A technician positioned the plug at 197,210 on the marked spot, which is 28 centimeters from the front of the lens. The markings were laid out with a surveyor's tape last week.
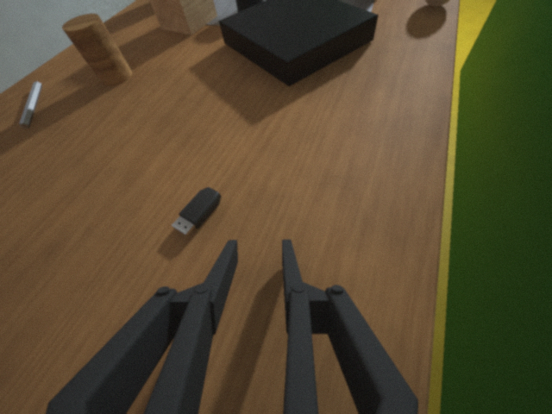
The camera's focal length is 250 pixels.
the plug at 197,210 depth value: 28 centimeters
